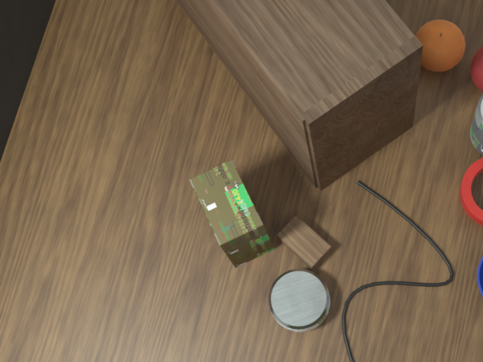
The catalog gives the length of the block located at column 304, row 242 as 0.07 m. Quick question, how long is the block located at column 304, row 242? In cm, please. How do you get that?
Physical size = 7.0 cm (from the question)
Answer: 7.0 cm
